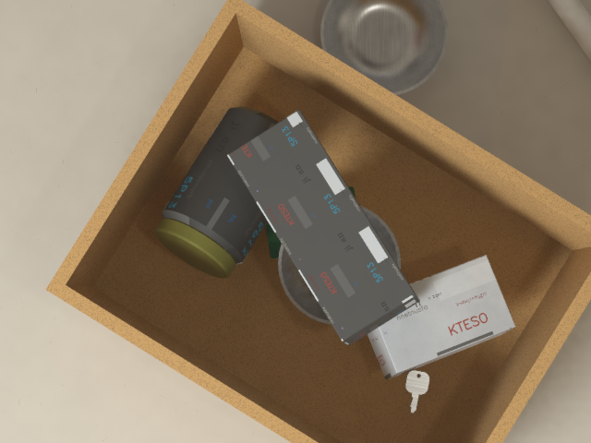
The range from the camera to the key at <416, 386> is 6ft.
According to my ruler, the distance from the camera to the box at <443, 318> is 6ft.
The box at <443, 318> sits 6ft from the camera.
